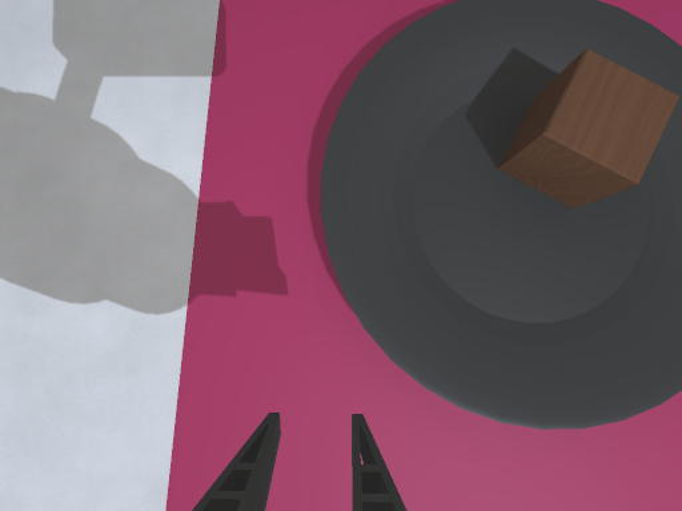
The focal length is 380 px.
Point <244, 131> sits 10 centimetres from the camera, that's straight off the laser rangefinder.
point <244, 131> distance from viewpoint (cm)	10
